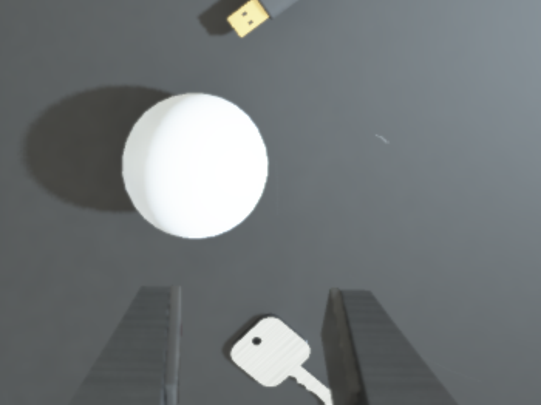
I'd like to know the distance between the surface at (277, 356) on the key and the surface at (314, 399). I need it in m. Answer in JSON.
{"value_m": 0.029}
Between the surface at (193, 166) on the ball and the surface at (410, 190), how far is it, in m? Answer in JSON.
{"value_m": 0.099}
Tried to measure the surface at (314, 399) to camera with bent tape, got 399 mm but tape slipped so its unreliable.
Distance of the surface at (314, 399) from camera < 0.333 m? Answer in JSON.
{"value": true}
